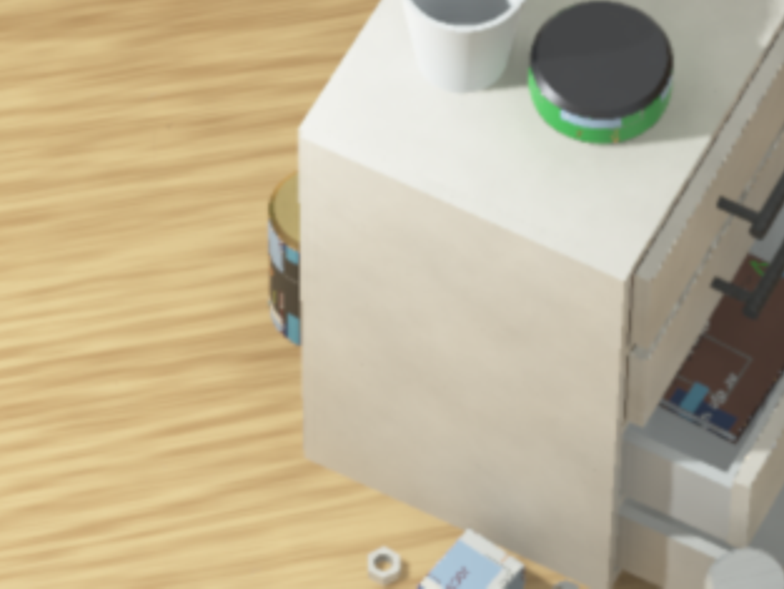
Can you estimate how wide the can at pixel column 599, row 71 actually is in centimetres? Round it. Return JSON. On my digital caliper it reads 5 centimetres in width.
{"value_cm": 5}

